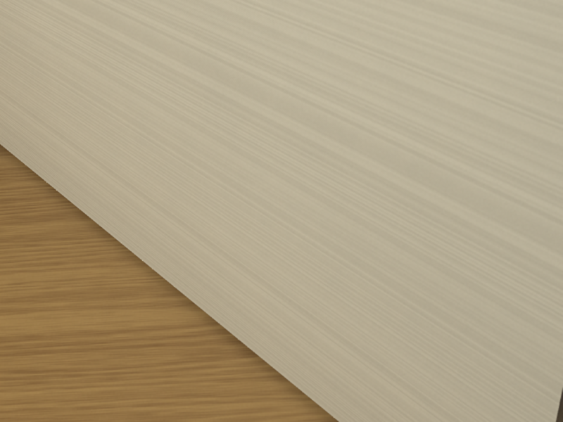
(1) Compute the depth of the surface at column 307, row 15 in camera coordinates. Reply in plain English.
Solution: Measured from the camera, the surface at column 307, row 15 is 159 millimeters away.
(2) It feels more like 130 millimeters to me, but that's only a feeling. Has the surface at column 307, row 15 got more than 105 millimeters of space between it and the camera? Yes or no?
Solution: Yes
